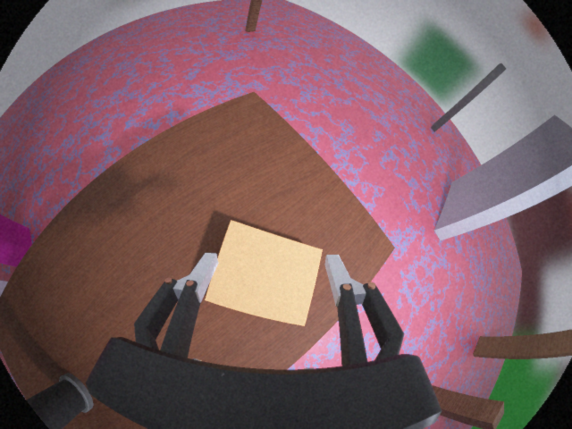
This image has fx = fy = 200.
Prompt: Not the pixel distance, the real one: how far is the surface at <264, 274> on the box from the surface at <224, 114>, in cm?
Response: 35

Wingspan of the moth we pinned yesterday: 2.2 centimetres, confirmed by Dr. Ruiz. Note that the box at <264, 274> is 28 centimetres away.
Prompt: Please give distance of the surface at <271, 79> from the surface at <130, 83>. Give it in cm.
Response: 129.2

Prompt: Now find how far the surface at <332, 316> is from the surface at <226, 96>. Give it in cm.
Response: 152.2

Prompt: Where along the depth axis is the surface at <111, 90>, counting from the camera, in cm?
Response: 103.3

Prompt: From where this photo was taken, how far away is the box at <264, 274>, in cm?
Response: 28

